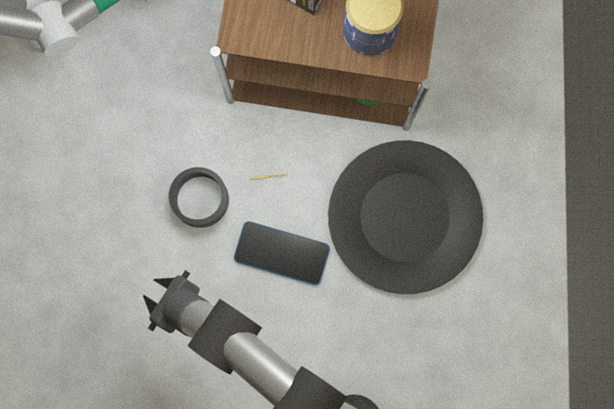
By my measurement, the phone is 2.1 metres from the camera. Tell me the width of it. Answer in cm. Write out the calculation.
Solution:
Distance from the camera = 210.0 cm (given)
Opposite edges: (275, 273), (287, 232)
Apparent size = √((287 − 275)² + (273 − 232)²) = 43 px
Focal length ≈ 1010 px
Real size = distance from the camera × apparent size / focal length = 210.0 × 43 / 1010 = 8.9 cm
